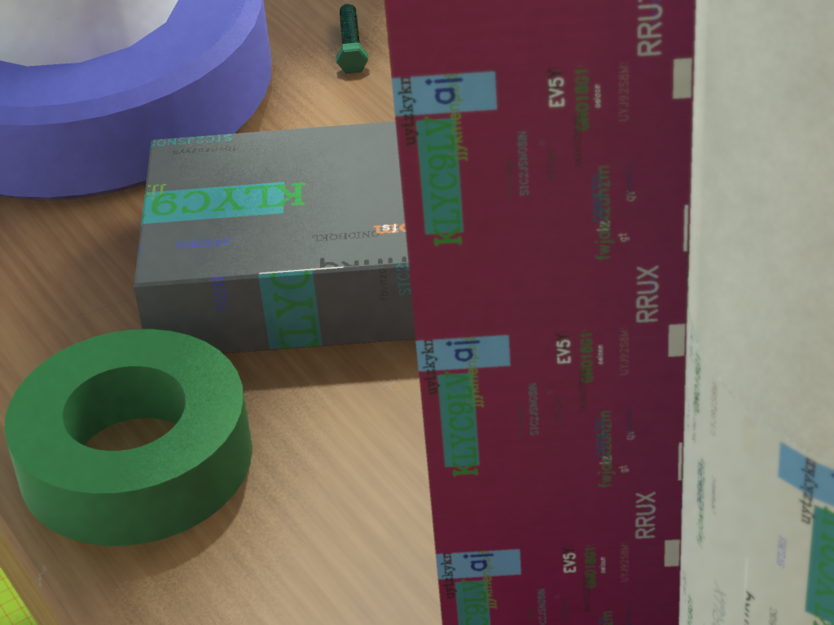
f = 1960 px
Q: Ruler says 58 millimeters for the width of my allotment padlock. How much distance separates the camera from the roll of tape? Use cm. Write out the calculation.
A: True span ≈ 6.0 cm
Opposite edges: (14, 465), (246, 410)
Span in the image = √((246 - 14)² + (465 - 410)²) = 238 px
Depth = focal length · true span / span in the image = 1960 · 6.0 / 238 = 49.4 cm
